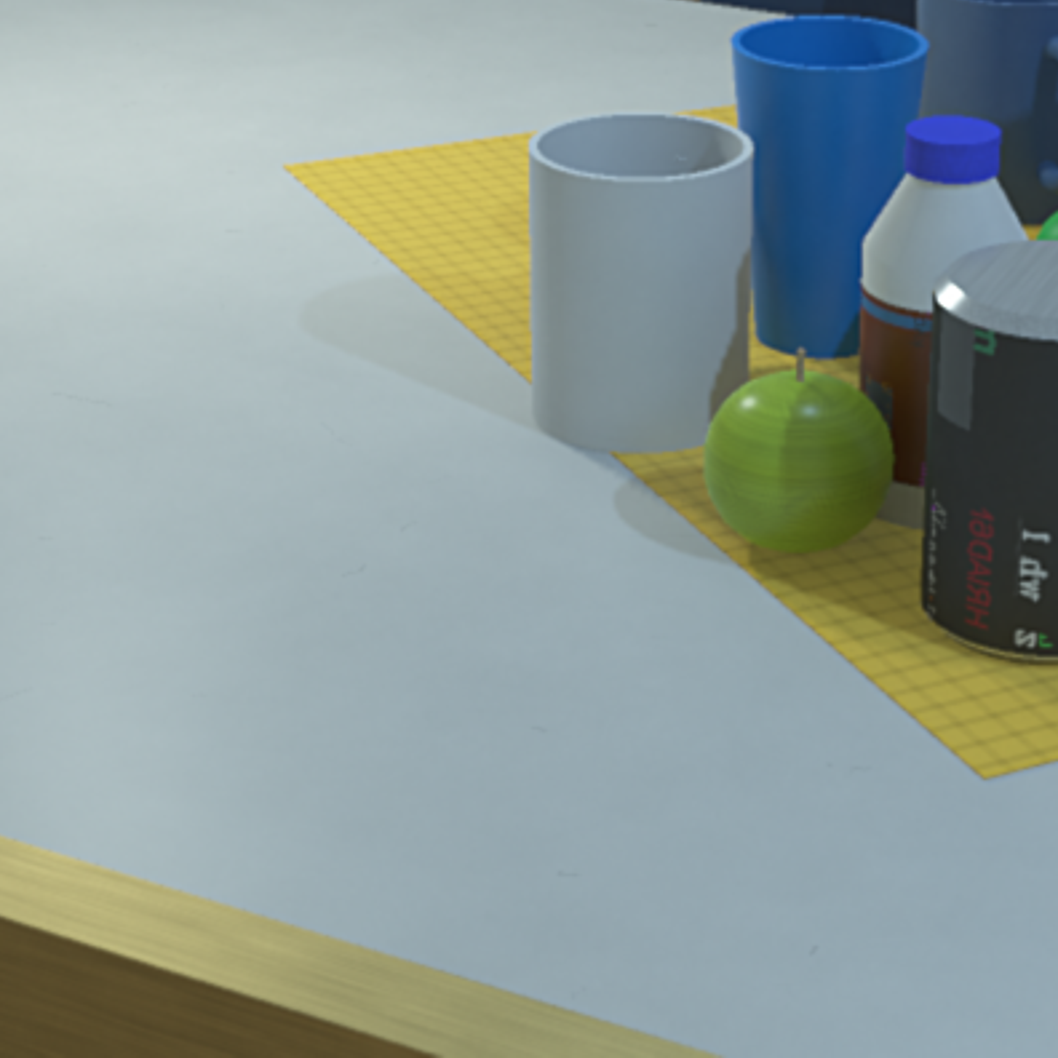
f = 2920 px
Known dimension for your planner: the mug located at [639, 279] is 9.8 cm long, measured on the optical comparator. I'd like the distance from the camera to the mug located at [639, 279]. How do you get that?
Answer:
True size ~ 9.8 cm, as given
Opposite edges: (641, 113), (641, 452)
Size in pixels = 452 - 113 = 339 px
Distance = focal length * true size / size in pixels = 2920 * 9.8 / 339 = 84.4 cm
